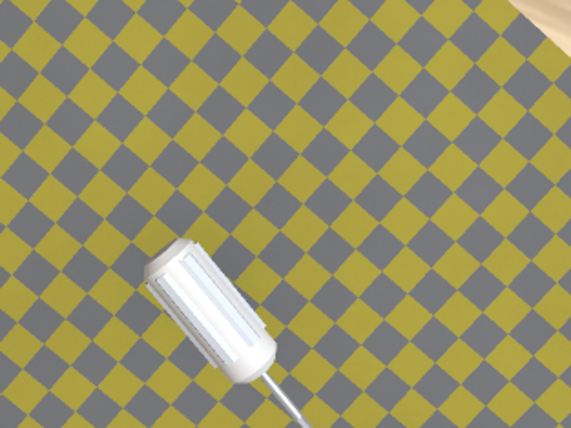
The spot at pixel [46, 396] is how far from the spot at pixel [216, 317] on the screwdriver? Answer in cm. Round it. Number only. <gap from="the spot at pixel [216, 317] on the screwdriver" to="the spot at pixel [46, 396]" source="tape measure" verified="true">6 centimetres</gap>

6

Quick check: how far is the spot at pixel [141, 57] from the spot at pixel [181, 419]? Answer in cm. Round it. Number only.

11

